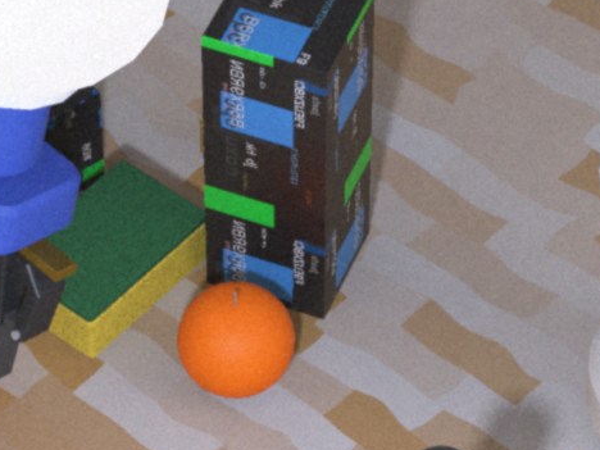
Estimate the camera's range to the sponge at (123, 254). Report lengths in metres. It's about 2.21 metres away.
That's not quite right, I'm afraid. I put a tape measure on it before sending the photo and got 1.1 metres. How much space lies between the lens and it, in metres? That's given as 1.1 metres.
